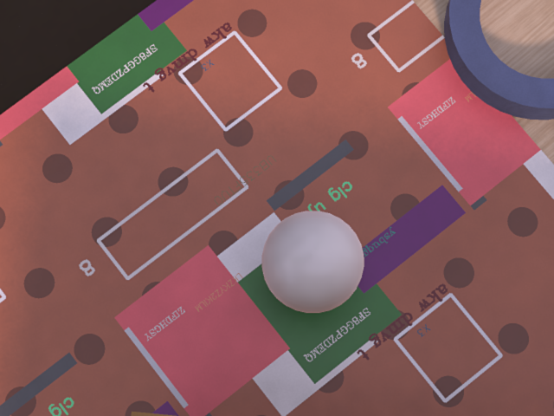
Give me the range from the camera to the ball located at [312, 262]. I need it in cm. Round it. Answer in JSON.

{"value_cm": 70}

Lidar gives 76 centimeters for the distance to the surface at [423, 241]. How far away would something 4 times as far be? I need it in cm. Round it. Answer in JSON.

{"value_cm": 304}

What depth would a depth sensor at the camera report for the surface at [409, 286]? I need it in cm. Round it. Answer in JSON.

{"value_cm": 75}

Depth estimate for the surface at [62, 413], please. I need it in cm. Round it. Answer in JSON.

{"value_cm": 74}

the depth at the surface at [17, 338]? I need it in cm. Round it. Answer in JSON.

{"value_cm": 75}

